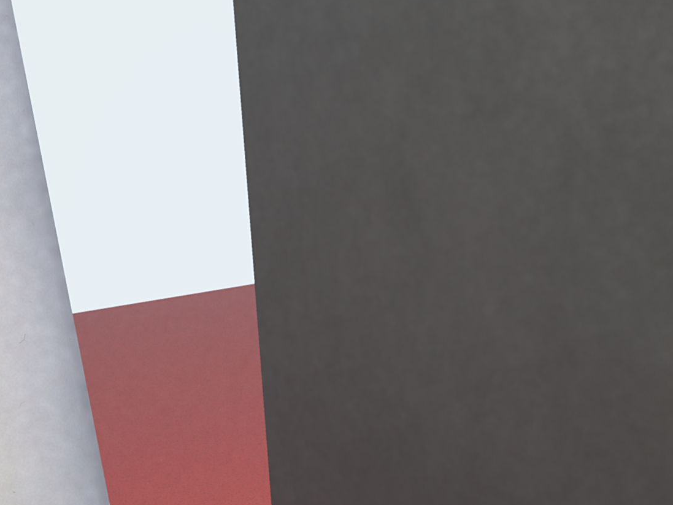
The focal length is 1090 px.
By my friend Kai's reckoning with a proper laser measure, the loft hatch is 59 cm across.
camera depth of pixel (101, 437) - 339.3 cm
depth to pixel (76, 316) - 504.6 cm
